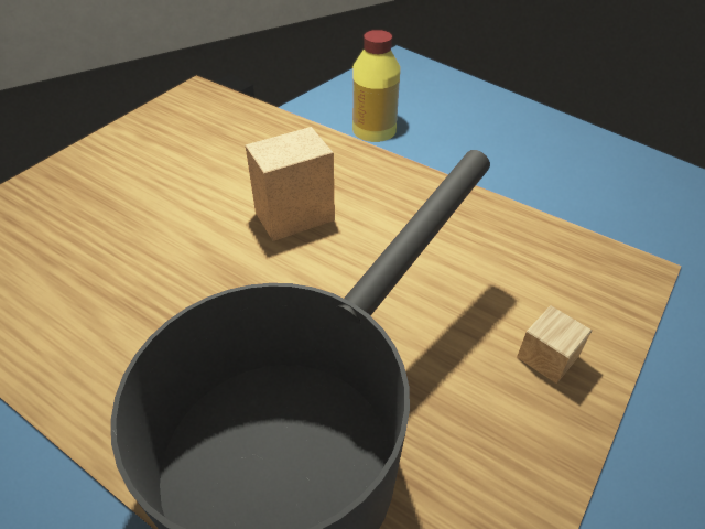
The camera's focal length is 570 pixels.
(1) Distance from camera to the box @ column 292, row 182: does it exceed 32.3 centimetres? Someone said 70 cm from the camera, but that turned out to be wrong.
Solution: yes
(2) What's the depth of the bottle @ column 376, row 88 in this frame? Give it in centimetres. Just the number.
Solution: 62.5
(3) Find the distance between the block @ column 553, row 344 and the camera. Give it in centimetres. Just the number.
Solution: 42.6
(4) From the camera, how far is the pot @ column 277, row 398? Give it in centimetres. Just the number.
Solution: 43
